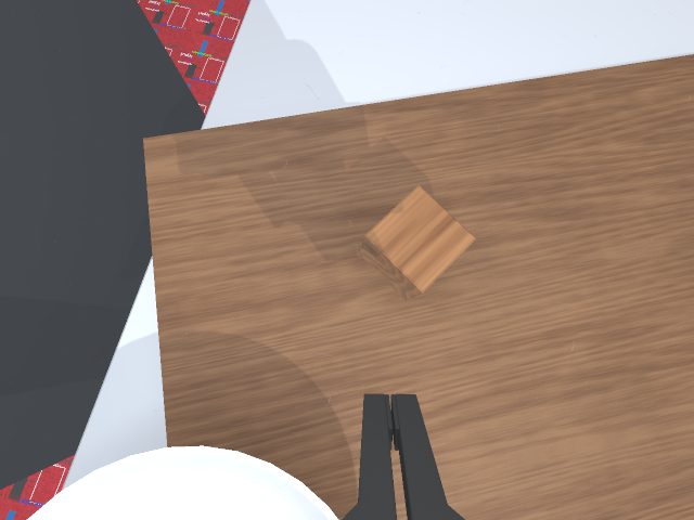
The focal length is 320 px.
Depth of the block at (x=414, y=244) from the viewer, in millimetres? Approximately 163 mm.
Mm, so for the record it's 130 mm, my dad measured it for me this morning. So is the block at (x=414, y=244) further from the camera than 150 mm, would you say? No.
